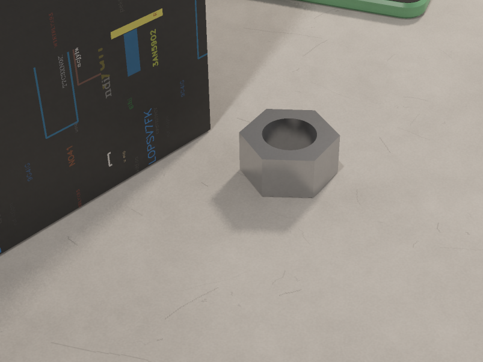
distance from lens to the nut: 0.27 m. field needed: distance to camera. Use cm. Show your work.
Depth = 27.0 cm (your figure)
So the depth is 27.0 cm.
